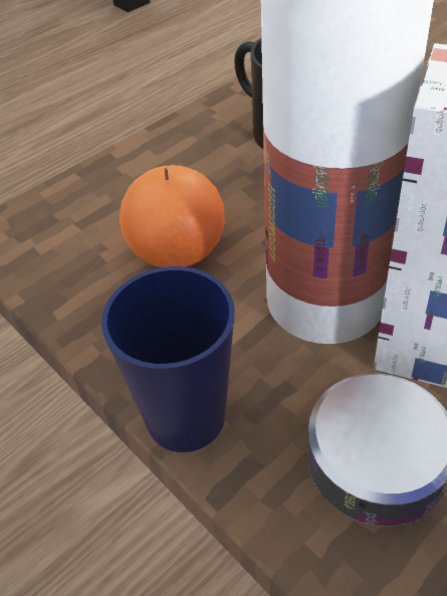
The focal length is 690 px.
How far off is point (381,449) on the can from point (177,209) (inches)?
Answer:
~8.5in.
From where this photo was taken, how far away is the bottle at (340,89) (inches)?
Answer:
~13.4in.
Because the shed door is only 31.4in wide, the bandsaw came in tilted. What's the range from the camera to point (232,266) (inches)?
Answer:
~21.5in.
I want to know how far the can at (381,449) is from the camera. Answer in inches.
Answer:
~15.6in.
